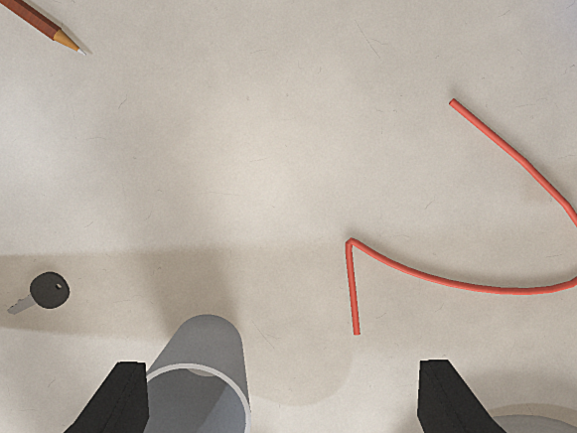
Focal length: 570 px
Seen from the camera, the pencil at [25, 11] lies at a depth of 34.3 centimeters.
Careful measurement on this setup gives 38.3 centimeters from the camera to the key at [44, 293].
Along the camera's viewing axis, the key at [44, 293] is 38.3 centimeters out.
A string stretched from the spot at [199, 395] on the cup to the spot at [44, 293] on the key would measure 12.7 centimeters.
